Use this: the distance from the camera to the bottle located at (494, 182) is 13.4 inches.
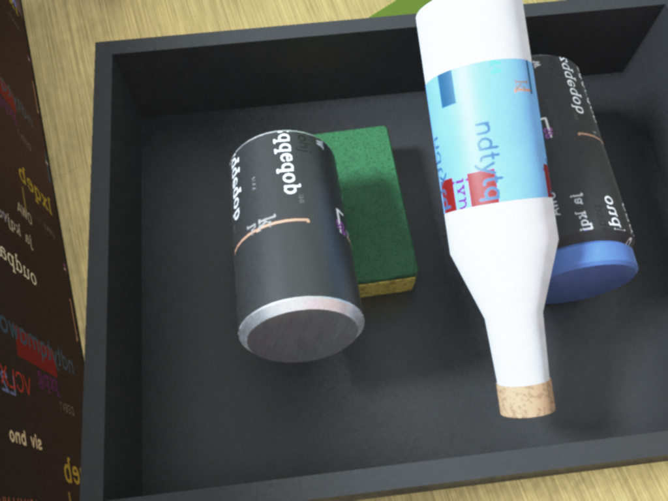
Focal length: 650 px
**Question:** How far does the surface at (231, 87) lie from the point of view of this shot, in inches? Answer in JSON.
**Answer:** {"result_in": 18.7}

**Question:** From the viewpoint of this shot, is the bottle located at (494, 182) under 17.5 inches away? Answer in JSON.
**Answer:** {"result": true}

